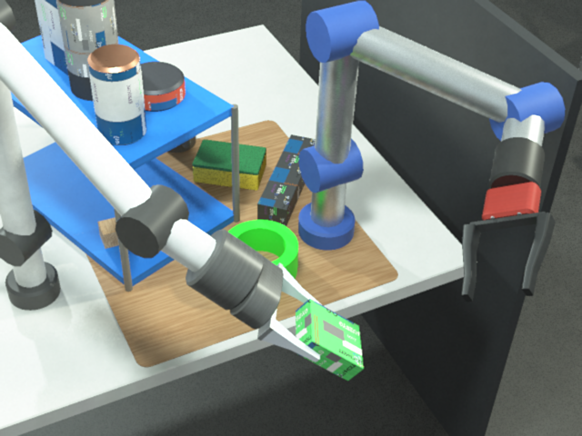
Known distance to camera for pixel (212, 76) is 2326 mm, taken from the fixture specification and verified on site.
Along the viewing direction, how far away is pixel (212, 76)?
2326 mm.
